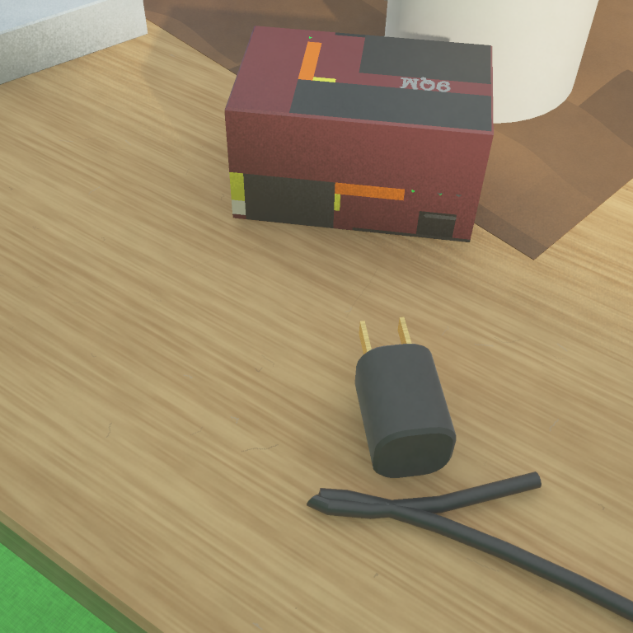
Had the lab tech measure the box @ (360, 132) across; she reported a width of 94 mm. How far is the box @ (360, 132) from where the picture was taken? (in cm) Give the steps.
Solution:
Actual span: about 9.4 cm (your figure)
Opposite edges: (225, 122), (490, 144)
Span in the image = sqrt((490 - 225)^2 + (144 - 122)^2) = 266 px
Focal length: about 820 px
Depth = focal length * actual span / span in the image = 820 * 9.4 / 266 = 29.0 cm
